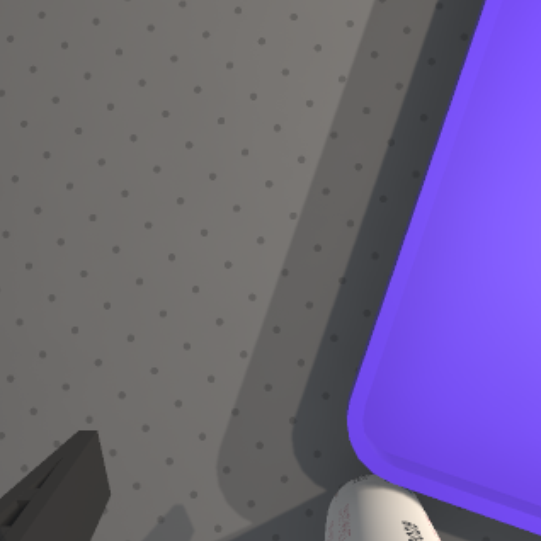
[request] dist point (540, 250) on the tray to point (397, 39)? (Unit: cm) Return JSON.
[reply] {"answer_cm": 14.5}
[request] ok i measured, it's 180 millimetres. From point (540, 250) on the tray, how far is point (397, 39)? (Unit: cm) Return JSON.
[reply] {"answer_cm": 18}
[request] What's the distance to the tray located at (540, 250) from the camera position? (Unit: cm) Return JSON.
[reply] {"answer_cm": 34.6}
